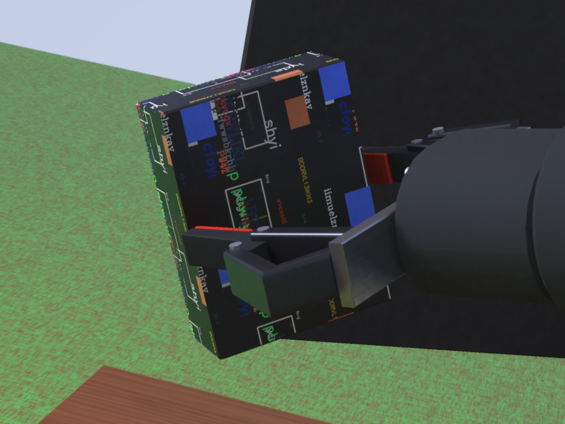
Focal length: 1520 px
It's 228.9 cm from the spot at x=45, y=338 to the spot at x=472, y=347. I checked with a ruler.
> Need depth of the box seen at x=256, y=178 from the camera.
63.8 cm.
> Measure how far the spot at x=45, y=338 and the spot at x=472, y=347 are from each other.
228.9 cm.
